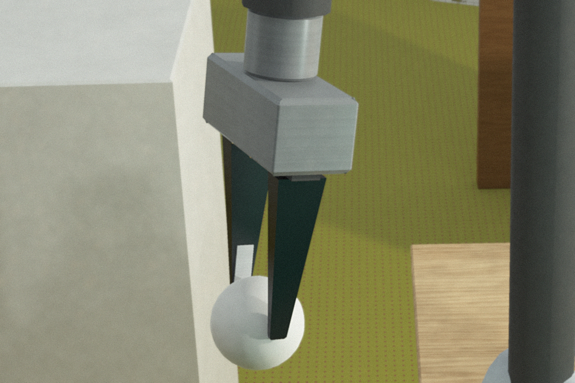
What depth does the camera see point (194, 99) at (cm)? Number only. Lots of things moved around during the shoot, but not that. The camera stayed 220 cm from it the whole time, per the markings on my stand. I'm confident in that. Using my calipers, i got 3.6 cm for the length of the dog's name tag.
220

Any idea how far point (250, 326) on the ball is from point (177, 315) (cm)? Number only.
112.8

